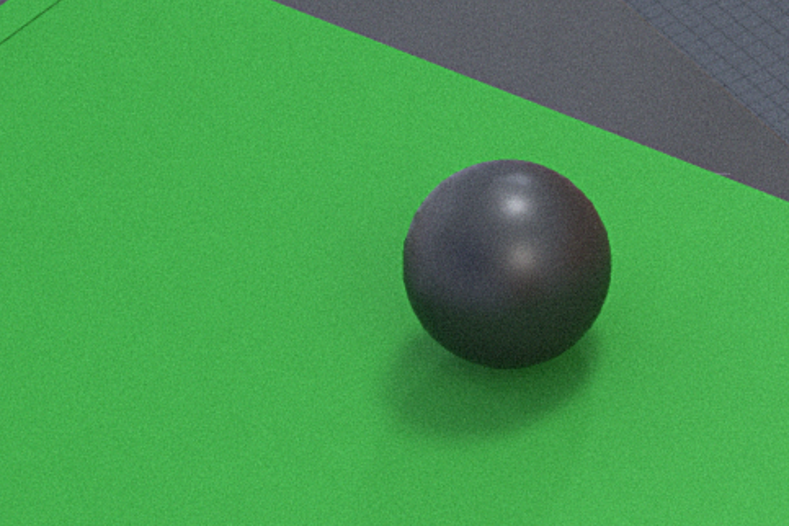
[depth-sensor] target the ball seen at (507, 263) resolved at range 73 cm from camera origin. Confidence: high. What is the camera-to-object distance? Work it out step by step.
Distance ≈ 73.0 cm, as given
Answer: 73.0 cm
